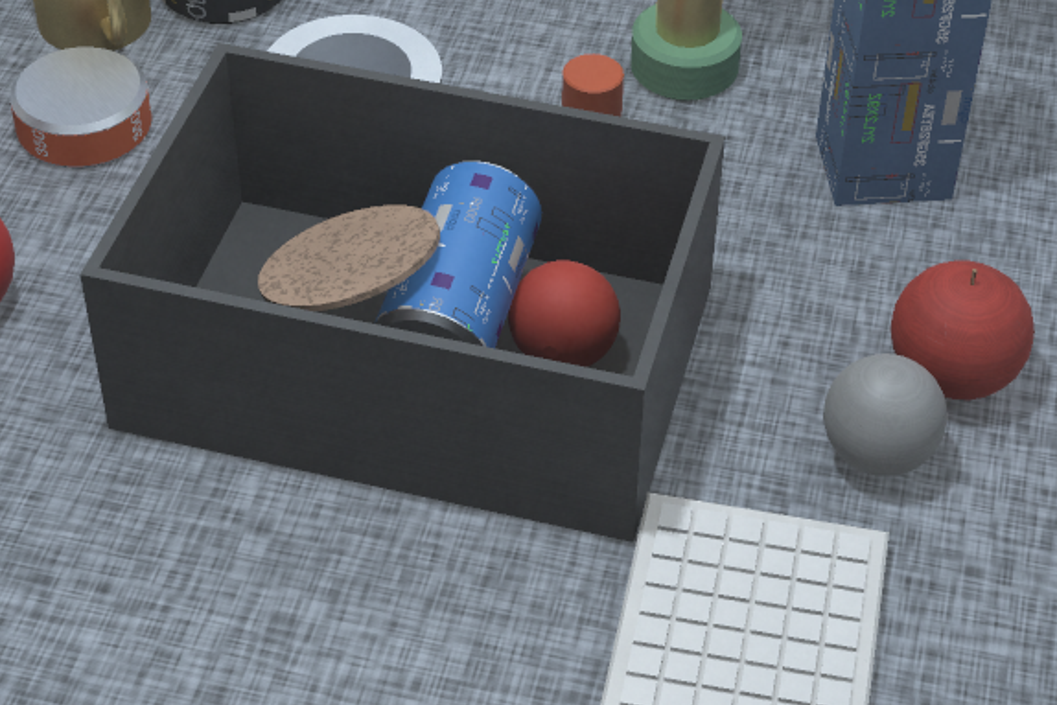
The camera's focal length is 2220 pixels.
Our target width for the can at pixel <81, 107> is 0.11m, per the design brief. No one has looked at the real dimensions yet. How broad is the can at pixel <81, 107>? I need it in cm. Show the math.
Depth ≈ 137.4 cm
Edges: (13, 118), (147, 96)
Apparent size = √((147 − 13)² + (118 − 96)²) = 136 px
Physical size = depth × apparent size / focal length = 137.4 × 136 / 2220 = 8.4 cm
